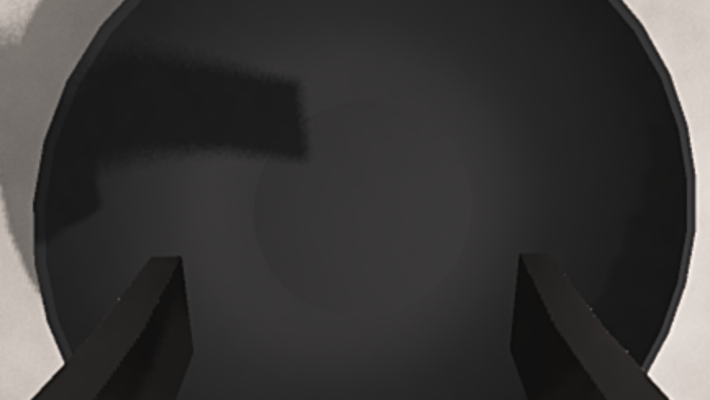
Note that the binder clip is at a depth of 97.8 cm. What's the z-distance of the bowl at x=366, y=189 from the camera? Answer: 23.2 cm
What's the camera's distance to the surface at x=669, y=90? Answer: 19.2 cm
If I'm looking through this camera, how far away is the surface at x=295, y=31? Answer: 21.1 cm
